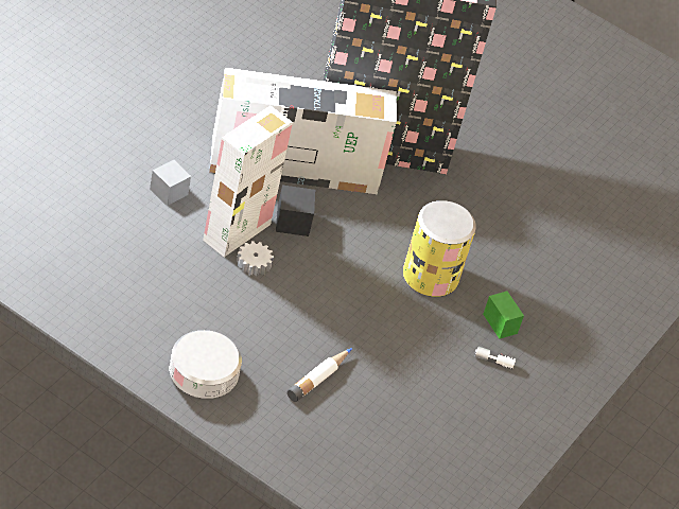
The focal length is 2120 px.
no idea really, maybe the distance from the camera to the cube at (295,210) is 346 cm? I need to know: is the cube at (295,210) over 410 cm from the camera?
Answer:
no
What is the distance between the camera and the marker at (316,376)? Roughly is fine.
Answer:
Somewhere near 258 cm.
